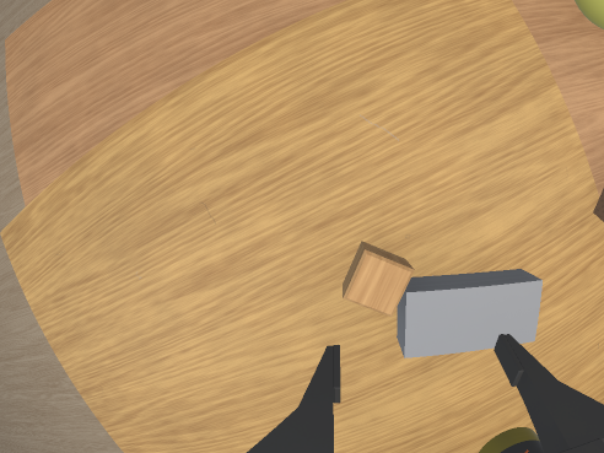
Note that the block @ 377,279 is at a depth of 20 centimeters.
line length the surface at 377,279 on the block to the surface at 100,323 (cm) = 23
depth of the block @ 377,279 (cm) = 20
